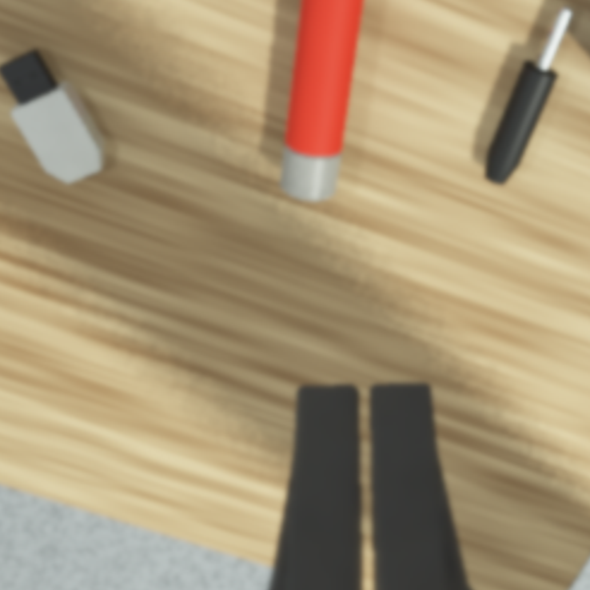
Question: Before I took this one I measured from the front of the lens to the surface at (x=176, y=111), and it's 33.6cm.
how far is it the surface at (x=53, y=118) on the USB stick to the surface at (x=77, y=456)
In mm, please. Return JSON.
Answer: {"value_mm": 118}

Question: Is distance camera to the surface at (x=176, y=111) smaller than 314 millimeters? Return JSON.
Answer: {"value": false}

